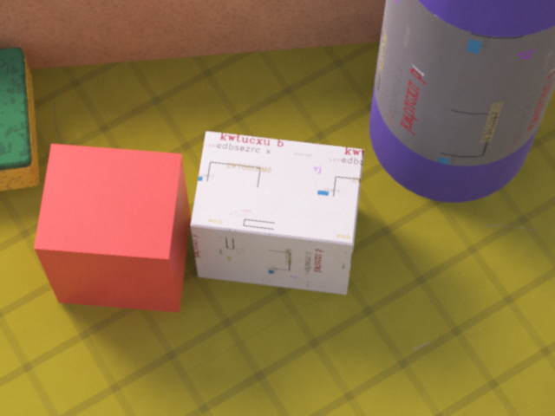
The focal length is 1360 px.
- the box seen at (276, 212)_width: 0.067 m
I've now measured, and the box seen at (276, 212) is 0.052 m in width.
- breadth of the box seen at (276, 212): 0.052 m
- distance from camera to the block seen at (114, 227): 0.428 m
